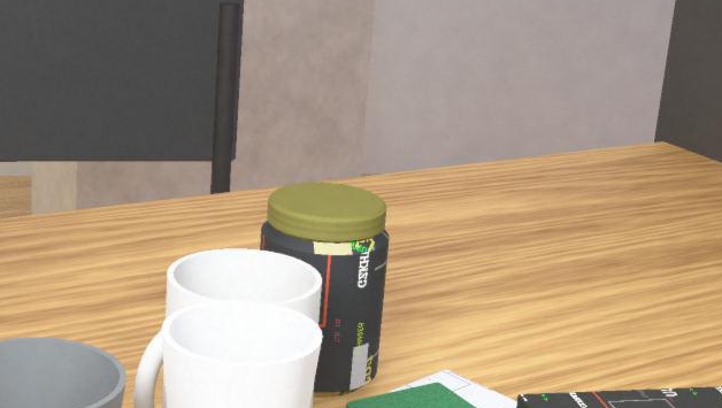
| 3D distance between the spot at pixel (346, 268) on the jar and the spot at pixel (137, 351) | 15.4 cm |
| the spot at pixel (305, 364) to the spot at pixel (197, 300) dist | 10 cm |
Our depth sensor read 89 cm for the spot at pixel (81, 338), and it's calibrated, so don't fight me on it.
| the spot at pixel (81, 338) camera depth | 89 cm |
